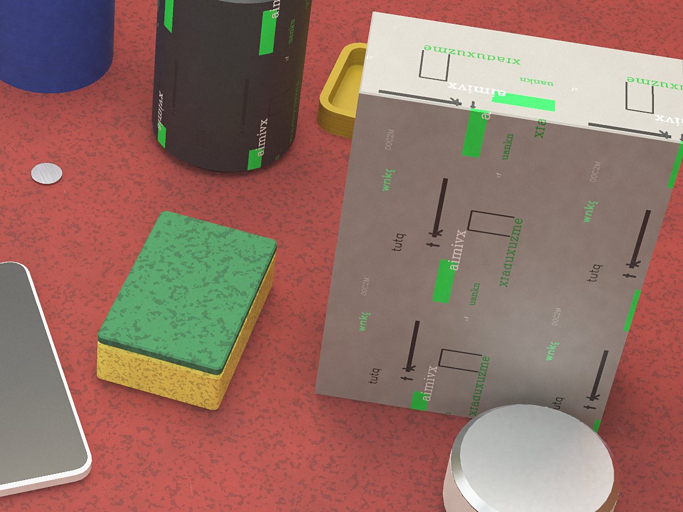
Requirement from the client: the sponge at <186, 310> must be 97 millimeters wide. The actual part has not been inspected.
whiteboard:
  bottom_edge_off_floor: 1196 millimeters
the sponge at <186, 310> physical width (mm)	72
